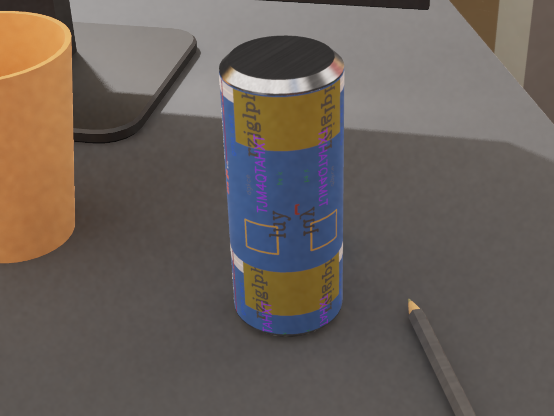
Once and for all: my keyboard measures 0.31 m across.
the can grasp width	0.052 m
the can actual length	0.139 m
